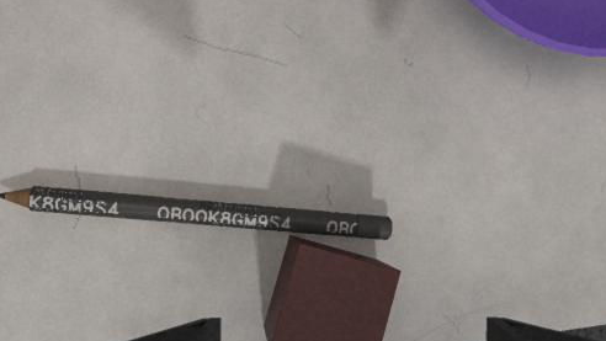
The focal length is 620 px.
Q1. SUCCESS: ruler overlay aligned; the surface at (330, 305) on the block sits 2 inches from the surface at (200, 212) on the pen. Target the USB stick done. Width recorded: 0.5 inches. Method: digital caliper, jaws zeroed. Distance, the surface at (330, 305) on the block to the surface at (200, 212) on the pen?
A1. That's given as 2 inches.

